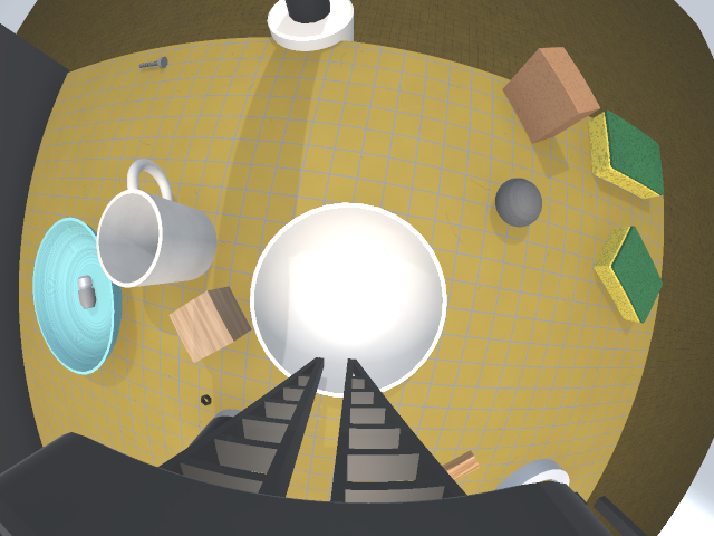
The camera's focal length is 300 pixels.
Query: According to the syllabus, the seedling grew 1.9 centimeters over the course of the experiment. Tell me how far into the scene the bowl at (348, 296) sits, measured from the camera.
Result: ~24.4 centimeters
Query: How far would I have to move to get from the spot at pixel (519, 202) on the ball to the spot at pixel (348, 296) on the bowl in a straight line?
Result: ~15.9 centimeters
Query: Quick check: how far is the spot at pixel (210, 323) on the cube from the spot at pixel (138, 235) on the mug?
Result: ~10.4 centimeters
